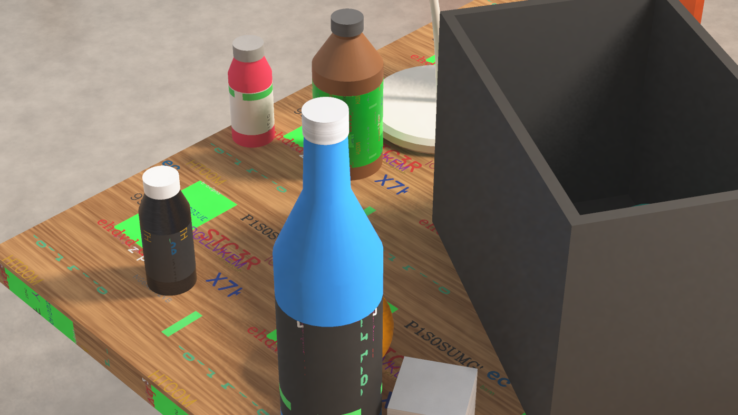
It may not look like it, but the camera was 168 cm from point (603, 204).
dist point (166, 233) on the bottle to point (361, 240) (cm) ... 36.8
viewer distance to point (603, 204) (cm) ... 168
